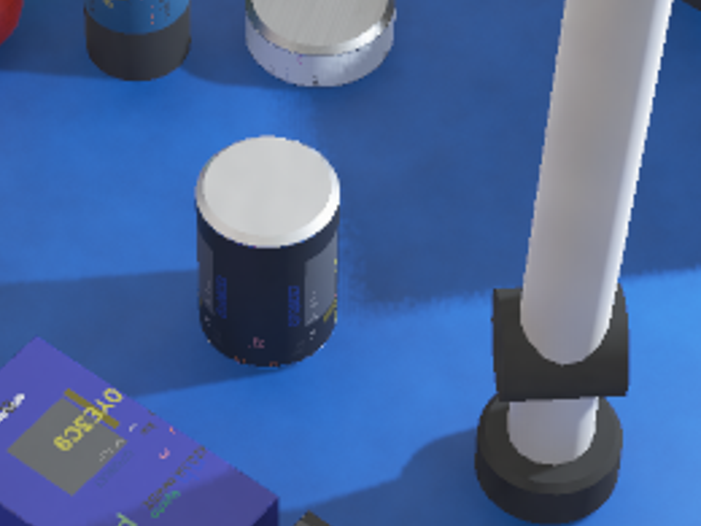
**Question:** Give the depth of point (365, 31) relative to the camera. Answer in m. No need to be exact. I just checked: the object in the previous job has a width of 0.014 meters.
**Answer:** It's about 2 meters away.

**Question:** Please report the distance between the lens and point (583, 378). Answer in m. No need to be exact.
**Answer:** Looks like 1.7 meters.

